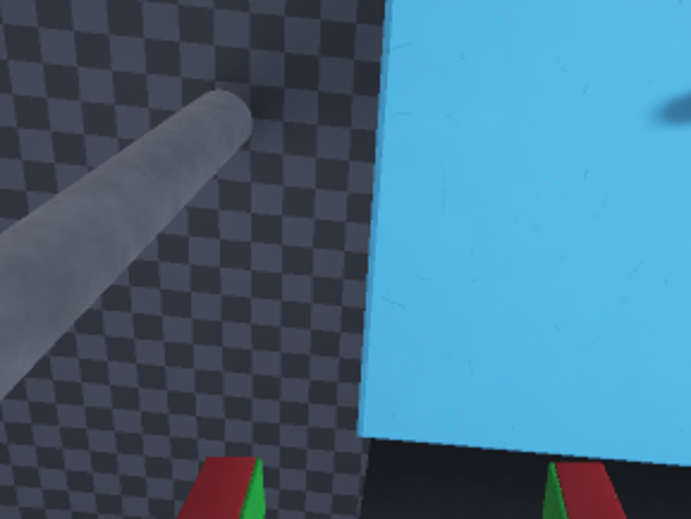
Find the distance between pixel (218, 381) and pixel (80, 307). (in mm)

Roughly 740 mm in a straight line.

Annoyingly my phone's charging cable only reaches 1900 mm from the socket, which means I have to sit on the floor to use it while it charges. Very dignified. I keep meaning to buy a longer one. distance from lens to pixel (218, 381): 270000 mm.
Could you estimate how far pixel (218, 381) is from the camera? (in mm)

It looks closer to 1351 mm, so I'd double-check that 270000 mm.

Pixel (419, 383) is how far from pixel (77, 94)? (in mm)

Roughly 1062 mm in a straight line.

